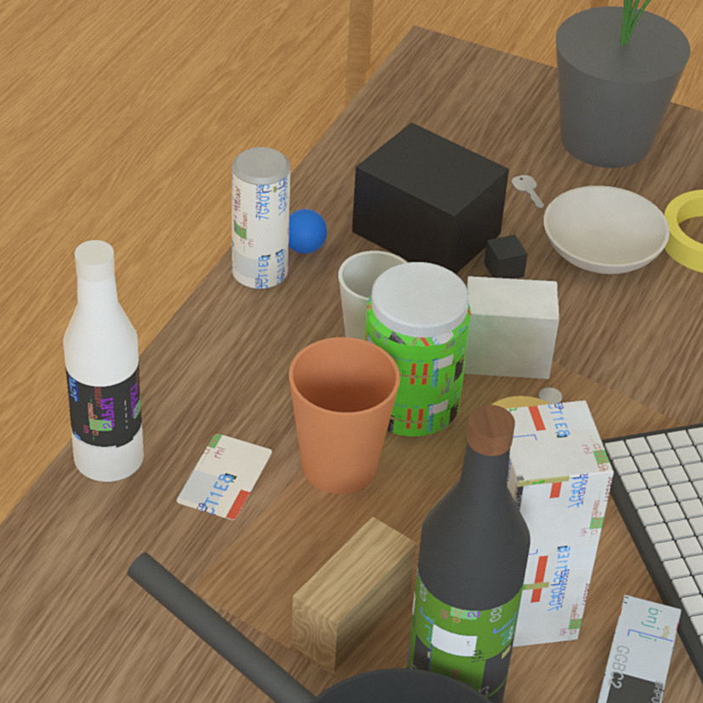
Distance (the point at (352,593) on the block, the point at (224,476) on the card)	0.2 m
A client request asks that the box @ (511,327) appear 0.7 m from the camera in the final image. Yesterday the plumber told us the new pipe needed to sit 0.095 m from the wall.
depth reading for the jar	1.5 m
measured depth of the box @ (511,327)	1.6 m
